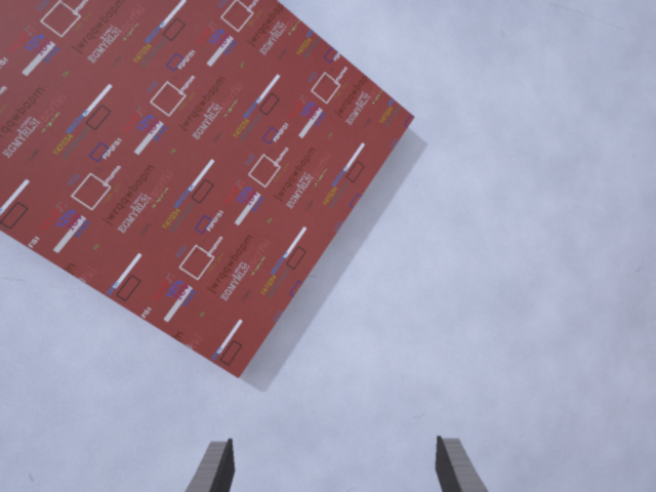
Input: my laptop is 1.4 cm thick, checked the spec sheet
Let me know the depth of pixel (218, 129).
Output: About 19.5 cm.
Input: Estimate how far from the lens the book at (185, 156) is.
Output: About 19 cm.
